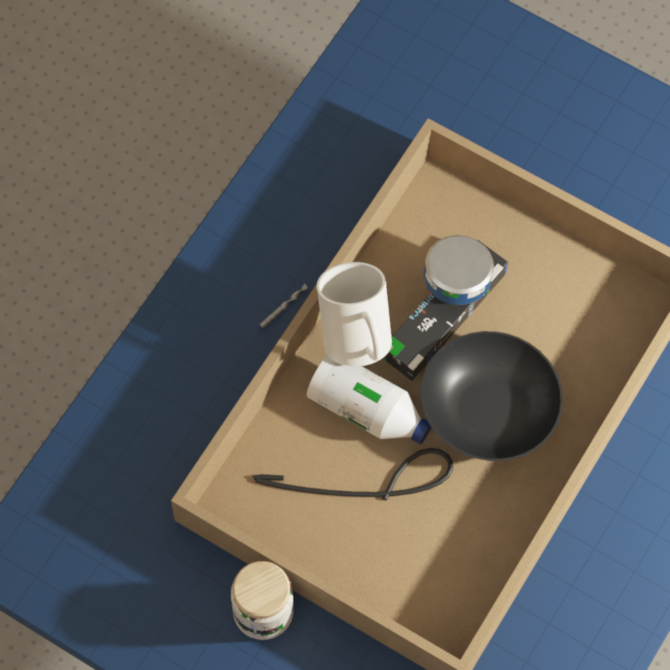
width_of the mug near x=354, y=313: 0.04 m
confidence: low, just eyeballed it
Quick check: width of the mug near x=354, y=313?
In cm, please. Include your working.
Depth ~ 271.5 cm
Opposite edges: (321, 318), (388, 310)
Apparent size = sqrt((388 - 321)**2 + (318 - 310)**2) = 67 px
Focal length ~ 2270 px
Physical size = depth * apparent size / focal length = 271.5 * 67 / 2270 = 8.0 cm
